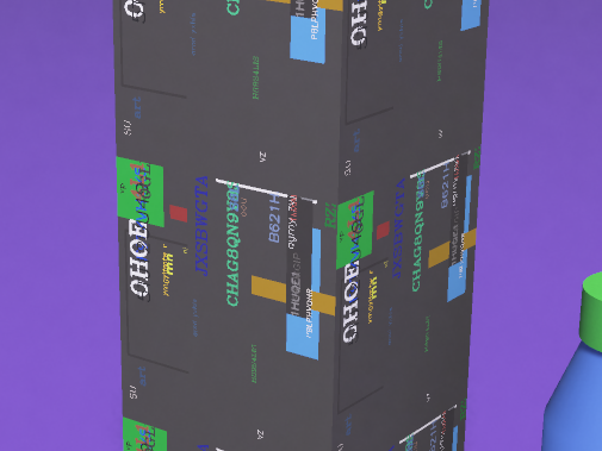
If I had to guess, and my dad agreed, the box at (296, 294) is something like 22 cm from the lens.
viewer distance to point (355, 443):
40.3 cm
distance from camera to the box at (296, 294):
38.9 cm
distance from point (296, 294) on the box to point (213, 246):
2.6 cm
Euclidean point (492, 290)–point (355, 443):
34 cm
